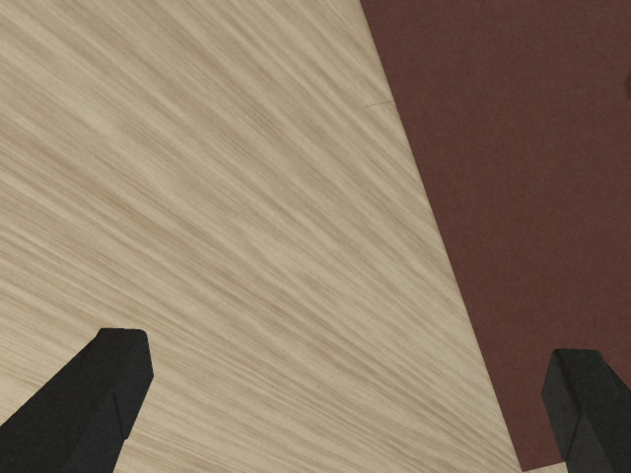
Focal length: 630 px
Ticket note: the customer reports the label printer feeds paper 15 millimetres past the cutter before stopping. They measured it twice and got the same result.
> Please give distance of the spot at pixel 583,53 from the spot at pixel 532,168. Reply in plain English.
I get 52 millimetres.
